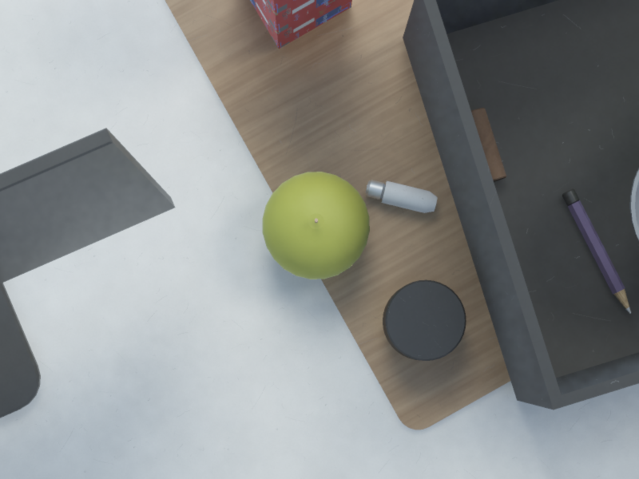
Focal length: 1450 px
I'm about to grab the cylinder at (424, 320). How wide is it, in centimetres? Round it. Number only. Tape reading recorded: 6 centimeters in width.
6
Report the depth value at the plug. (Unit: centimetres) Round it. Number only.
108
